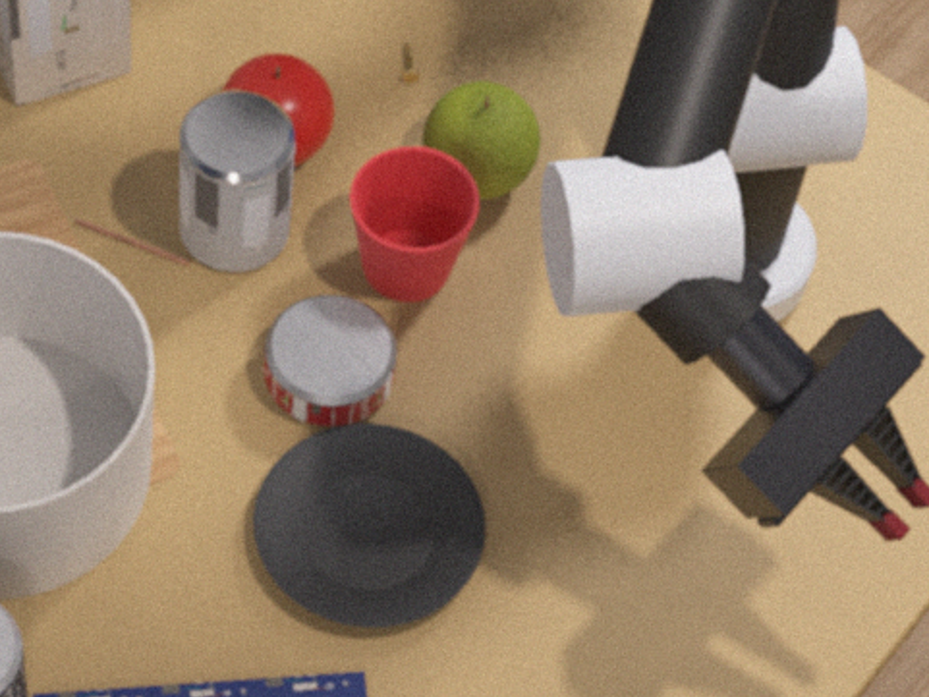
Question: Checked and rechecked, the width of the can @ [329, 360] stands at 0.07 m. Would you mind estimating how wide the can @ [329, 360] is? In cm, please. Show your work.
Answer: Actual size = 7.0 cm, as given
No estimate is needed, so the answer is 7.0 cm.
